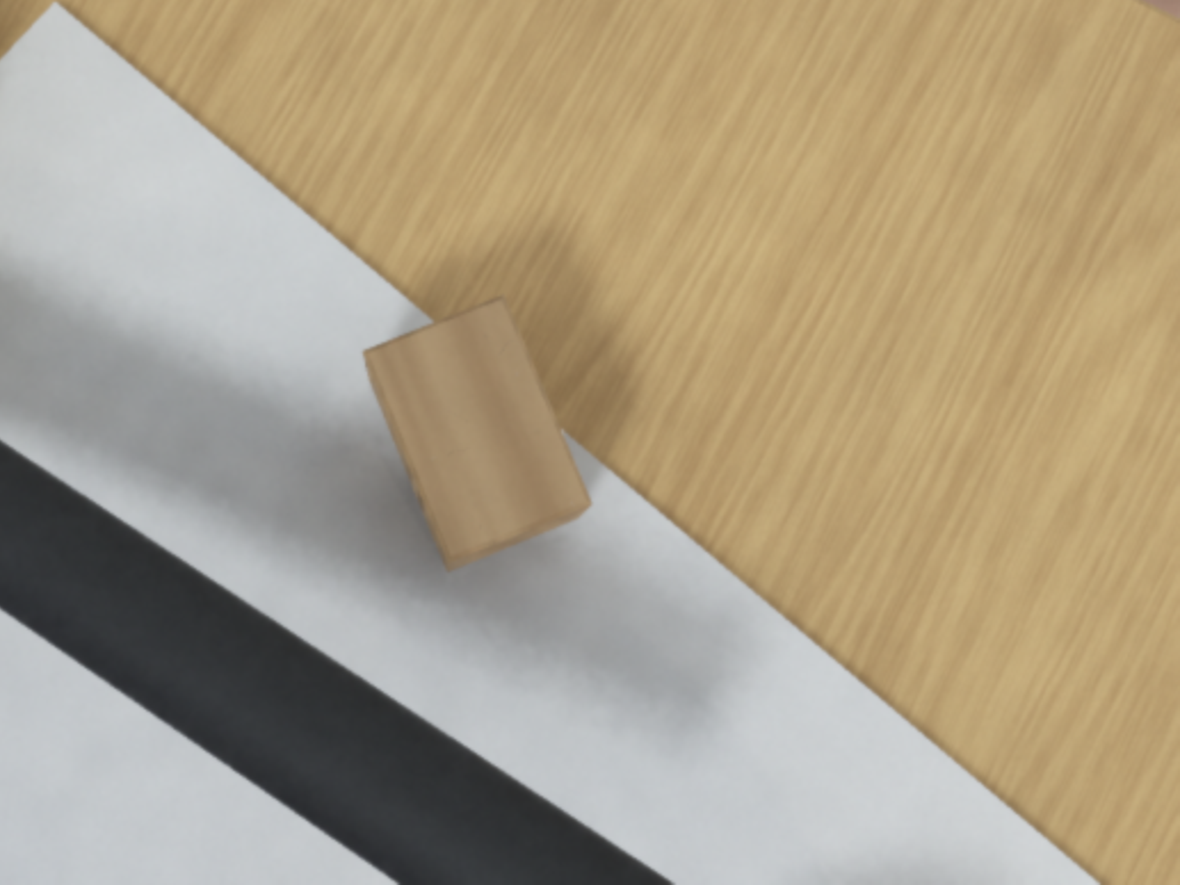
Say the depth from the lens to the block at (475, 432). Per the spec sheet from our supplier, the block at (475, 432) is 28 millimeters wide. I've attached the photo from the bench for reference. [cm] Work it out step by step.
Real span = 2.8 cm (as stated)
Opposite edges: (402, 463), (549, 402)
Apparent span = sqrt((549 - 402)^2 + (463 - 402)^2) = 159 px
Focal length ≈ 1820 px
Distance from the camera = focal length * real span / apparent span = 1820 * 2.8 / 159 = 32.1 cm
